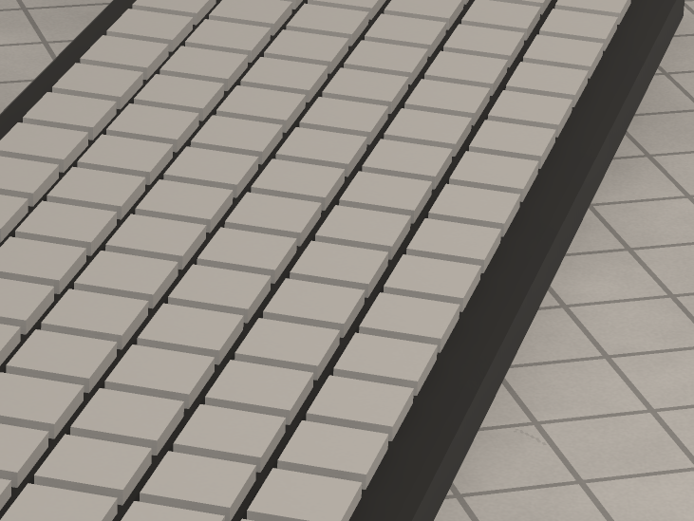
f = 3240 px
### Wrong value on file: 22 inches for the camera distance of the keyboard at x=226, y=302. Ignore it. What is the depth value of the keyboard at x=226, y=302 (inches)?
24.5

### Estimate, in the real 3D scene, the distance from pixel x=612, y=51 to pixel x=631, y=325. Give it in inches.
4.8

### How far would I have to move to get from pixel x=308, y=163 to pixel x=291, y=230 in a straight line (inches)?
1.5

